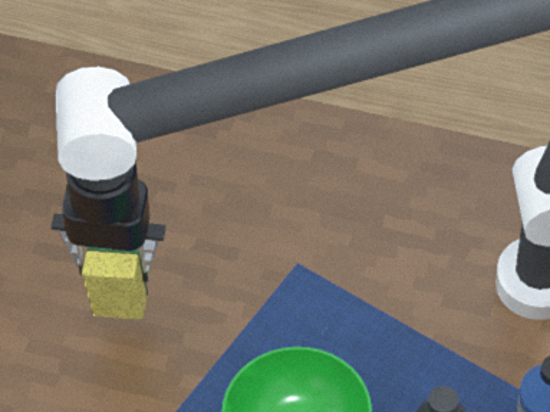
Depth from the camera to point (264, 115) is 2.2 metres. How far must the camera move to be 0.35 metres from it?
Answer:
1.85 metres
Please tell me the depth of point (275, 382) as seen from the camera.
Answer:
roughly 1.97 metres
